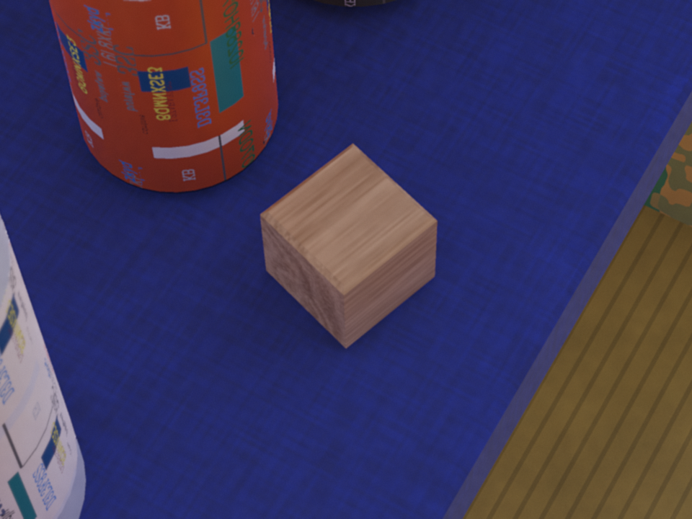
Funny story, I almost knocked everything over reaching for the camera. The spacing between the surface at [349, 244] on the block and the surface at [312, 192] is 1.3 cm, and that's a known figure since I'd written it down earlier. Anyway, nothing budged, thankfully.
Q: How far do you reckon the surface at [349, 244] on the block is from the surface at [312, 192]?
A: 1.3 cm
